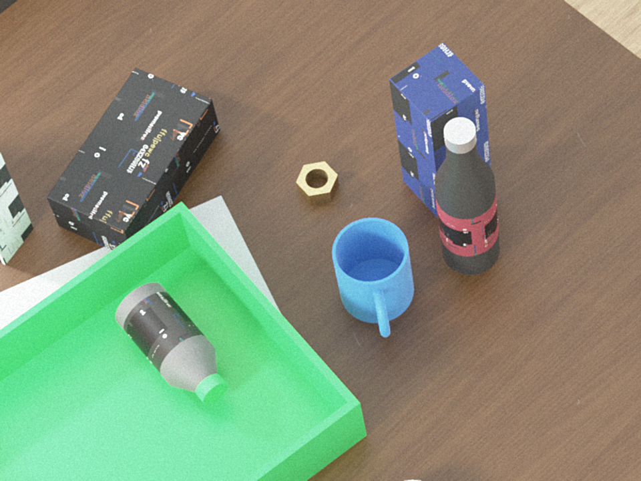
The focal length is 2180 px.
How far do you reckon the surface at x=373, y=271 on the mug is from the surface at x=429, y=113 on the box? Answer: Somewhere around 0.2 metres.
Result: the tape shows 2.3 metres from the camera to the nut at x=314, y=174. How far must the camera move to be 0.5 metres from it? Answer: That comes to 1.8 metres.
